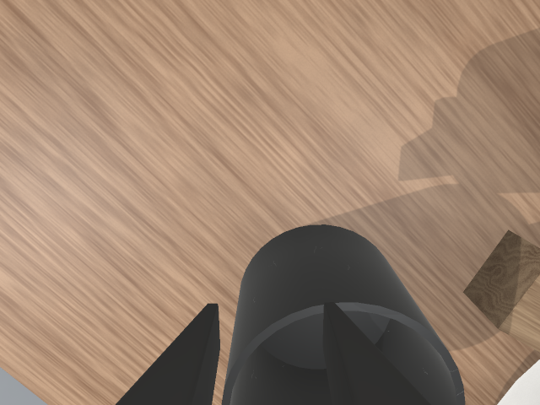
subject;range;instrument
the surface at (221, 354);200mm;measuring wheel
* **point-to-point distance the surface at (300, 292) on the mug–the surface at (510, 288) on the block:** 88mm
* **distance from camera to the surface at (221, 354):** 200mm
